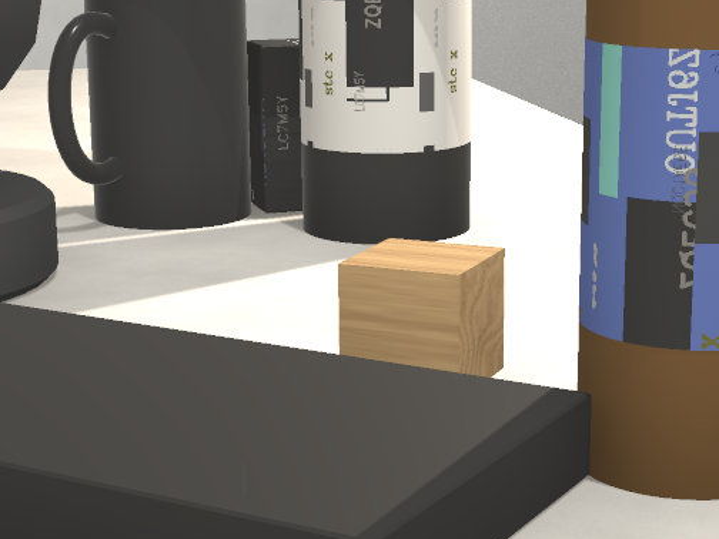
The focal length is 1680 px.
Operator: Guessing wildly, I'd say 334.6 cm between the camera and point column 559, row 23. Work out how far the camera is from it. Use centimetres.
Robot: 245.8 centimetres
